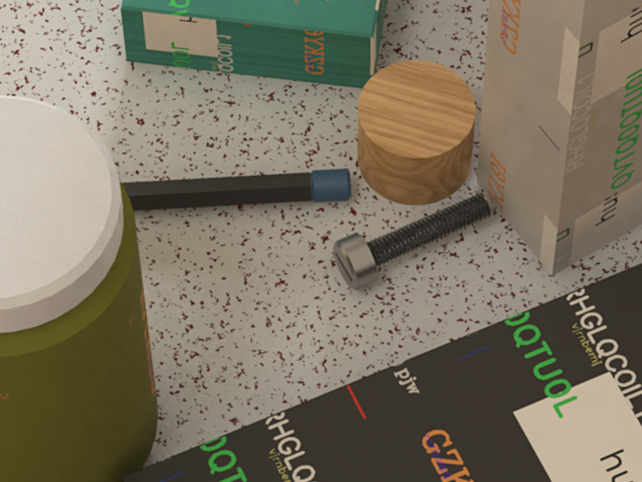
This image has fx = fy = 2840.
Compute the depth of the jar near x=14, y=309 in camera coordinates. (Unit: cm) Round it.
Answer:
68cm
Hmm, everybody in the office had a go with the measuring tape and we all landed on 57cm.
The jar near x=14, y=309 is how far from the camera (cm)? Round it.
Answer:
57cm
